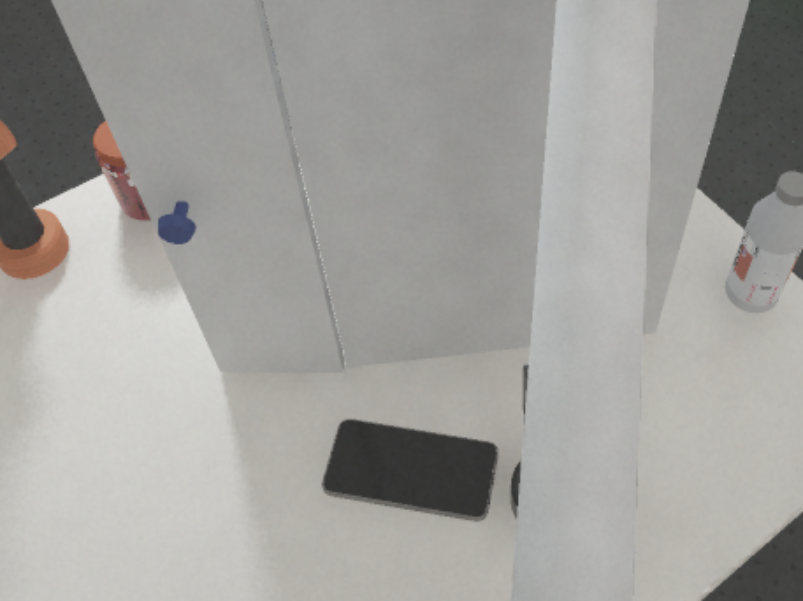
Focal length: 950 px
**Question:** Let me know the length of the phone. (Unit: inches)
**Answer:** approximately 5.9 in

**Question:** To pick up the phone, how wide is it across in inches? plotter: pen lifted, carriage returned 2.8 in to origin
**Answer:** approximately 2.8 in

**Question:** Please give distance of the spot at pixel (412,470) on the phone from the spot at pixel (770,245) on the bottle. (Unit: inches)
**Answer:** approximately 15.4 in

